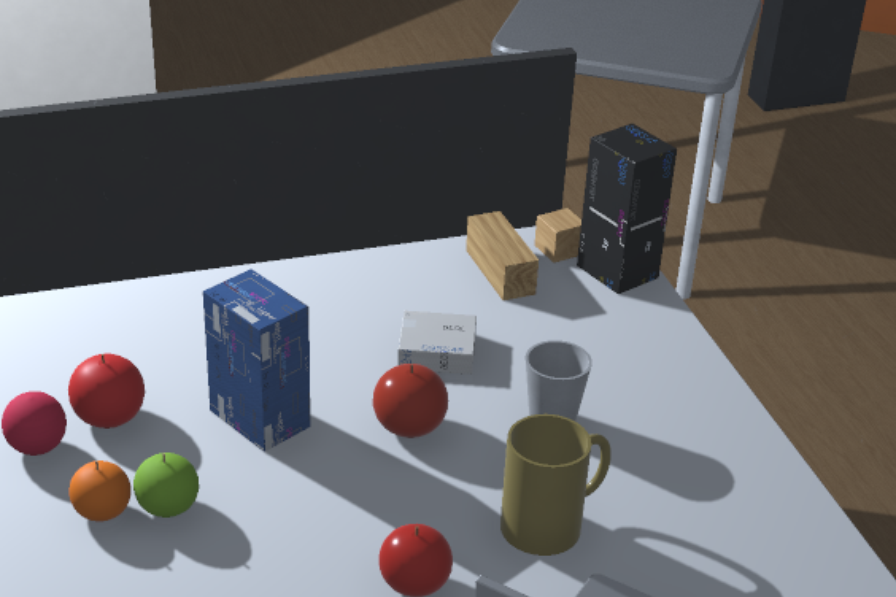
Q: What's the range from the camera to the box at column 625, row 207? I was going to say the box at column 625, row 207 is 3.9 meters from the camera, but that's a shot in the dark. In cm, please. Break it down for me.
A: Actual size ≈ 9.8 cm
Edges: (583, 204), (666, 213)
Size in the image = √((666 - 583)² + (213 - 204)²) = 83 px
Focal length ≈ 1530 px
Depth = focal length · actual size / size in the image = 1530 · 9.8 / 83 = 180.7 cm
